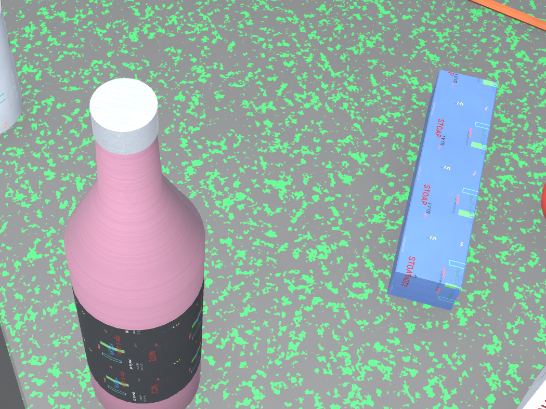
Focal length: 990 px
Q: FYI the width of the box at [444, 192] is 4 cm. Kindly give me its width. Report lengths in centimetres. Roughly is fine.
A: 4 cm
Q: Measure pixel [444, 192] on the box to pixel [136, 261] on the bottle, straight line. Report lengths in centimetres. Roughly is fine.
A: Approx. 26 cm
